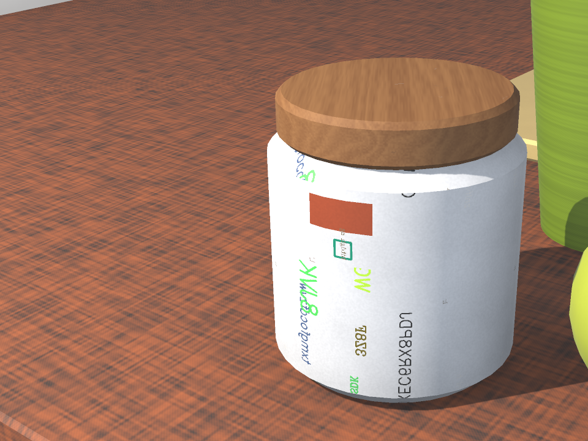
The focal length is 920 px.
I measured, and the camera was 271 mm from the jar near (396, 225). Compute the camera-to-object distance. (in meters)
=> The depth is 0.271 m.
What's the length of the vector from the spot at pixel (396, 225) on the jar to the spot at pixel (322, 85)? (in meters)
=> It comes to 0.059 m.
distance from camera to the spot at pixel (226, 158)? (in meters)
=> 0.525 m.
